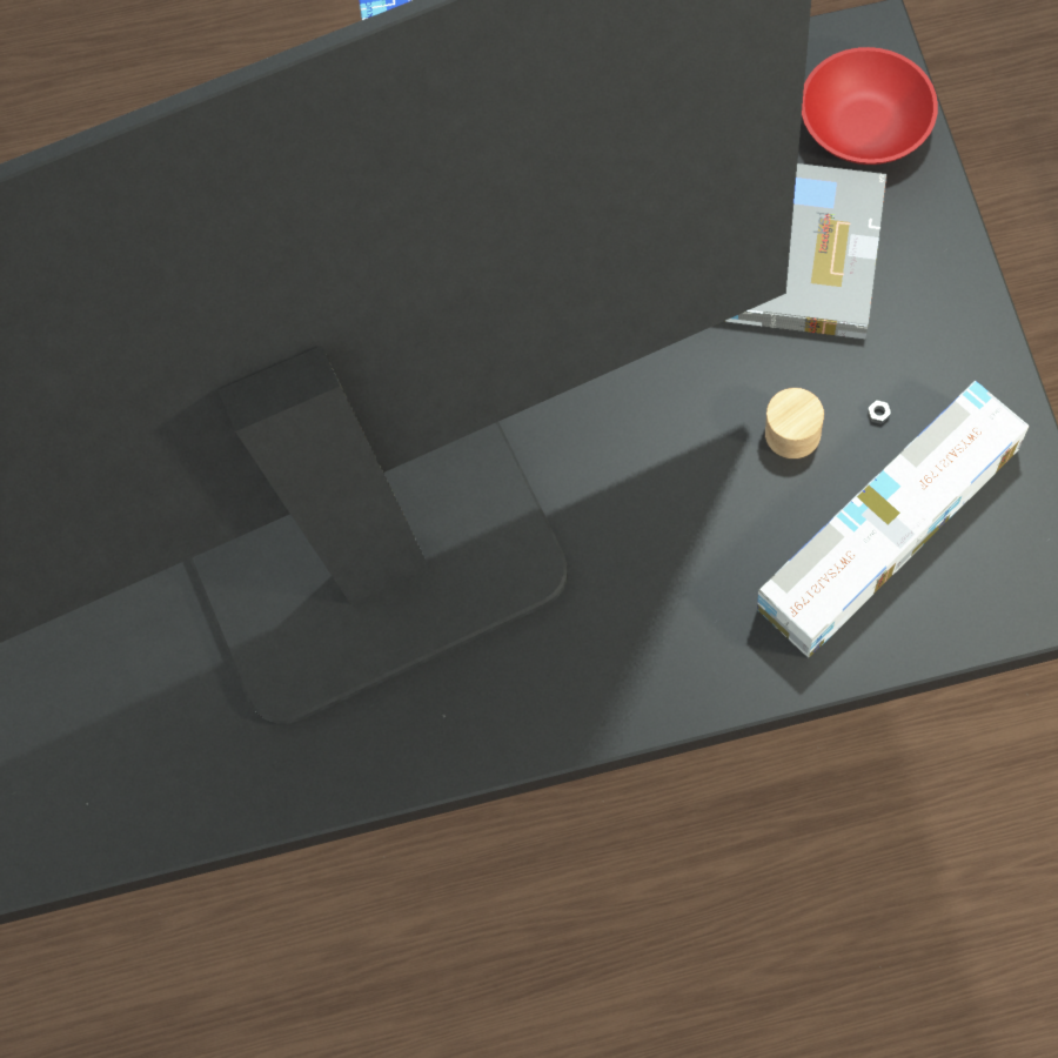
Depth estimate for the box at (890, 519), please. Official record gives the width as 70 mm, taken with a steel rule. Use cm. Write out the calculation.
Actual span = 7.0 cm (given)
Opposite edges: (864, 489), (920, 545)
Span in the image = sqrt((920 - 864)**2 + (545 - 489)**2) = 79 px
Focal length ~ 1620 px
Depth = focal length * actual span / span in the image = 1620 * 7.0 / 79 = 143.5 cm
